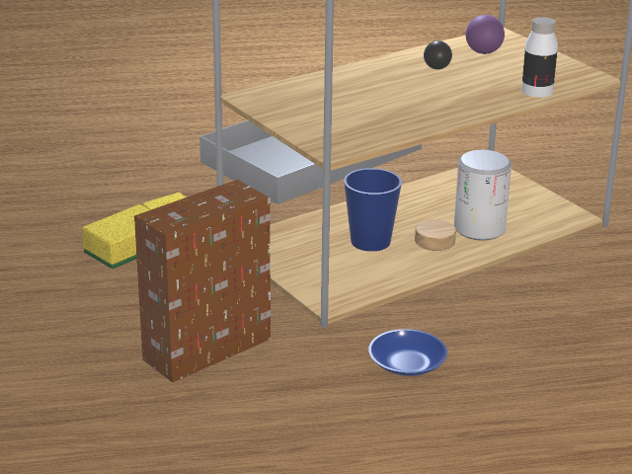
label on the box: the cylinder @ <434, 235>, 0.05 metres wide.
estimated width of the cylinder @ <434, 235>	0.05 metres
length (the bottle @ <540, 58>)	0.09 metres
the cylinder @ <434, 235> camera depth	1.71 metres
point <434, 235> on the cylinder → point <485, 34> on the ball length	0.26 metres
